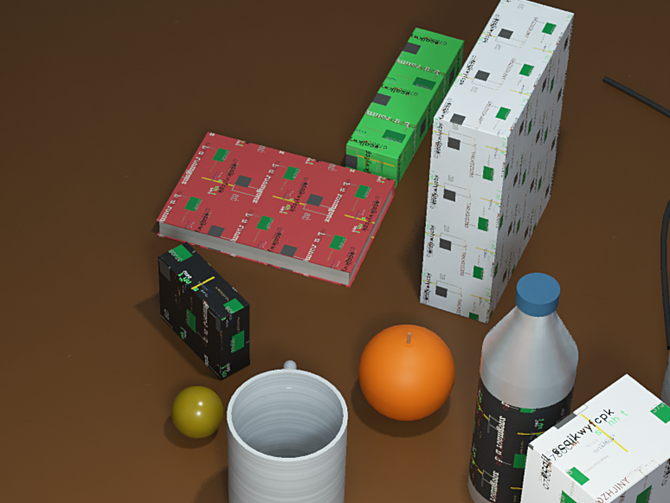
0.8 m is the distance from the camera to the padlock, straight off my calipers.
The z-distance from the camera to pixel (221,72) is 2.03 m.
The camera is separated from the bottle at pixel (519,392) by 1.58 m.
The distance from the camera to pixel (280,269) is 1.86 m.
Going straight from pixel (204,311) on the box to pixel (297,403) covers 0.12 m.
